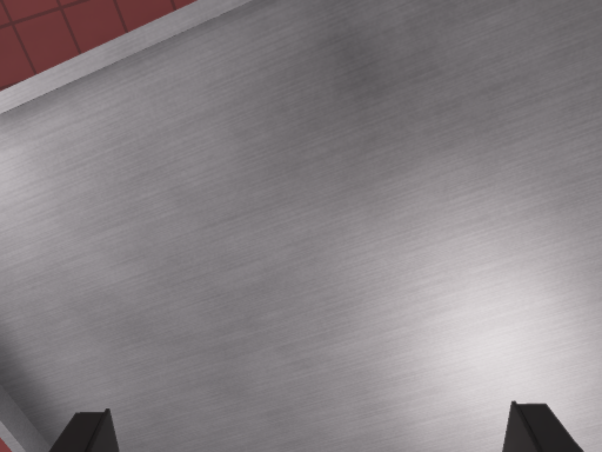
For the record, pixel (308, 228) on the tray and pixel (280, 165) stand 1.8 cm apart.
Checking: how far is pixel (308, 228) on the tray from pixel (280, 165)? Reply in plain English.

I get 1.8 cm.

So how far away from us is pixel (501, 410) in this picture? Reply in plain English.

That's 15.6 cm.

